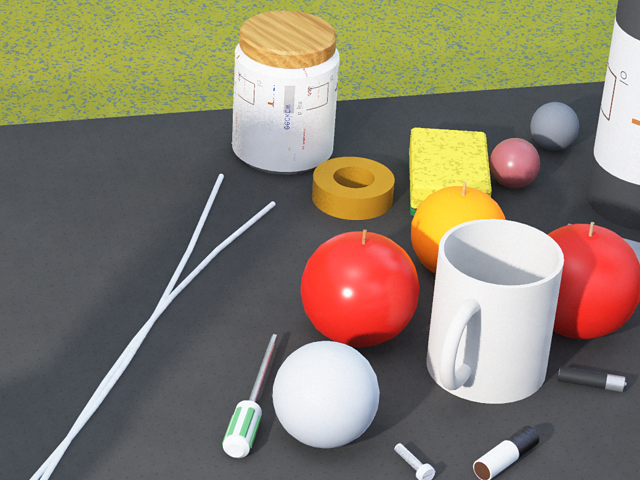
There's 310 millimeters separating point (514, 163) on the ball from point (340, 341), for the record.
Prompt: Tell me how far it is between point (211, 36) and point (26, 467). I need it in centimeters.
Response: 233.3

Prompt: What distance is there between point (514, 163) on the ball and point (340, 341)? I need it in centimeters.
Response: 31

